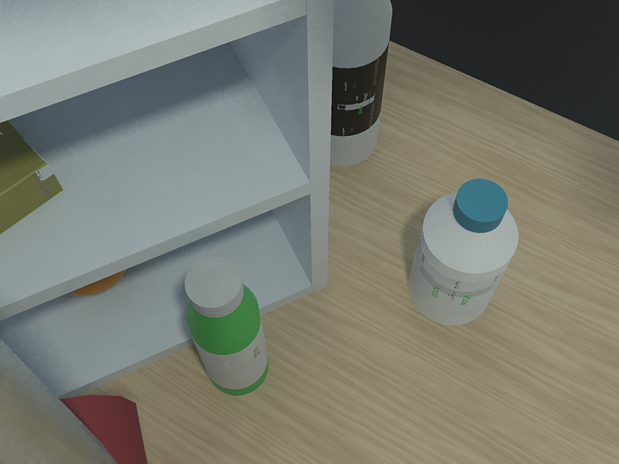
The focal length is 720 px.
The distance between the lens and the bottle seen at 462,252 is 43.2 centimeters.
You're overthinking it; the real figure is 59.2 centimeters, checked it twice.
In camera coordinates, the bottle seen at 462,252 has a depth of 59.2 centimeters.
